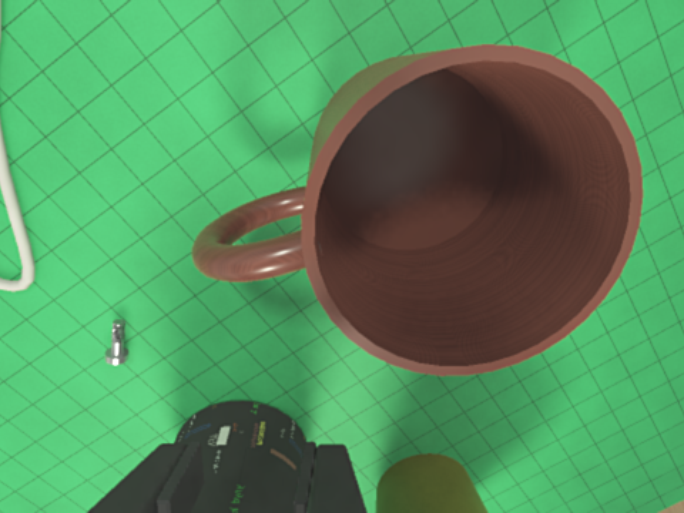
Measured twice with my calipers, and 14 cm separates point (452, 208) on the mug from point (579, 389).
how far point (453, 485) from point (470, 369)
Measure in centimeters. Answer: around 15.1 cm
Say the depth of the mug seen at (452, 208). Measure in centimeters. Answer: around 20.7 cm
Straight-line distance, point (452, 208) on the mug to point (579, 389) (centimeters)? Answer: 14 cm
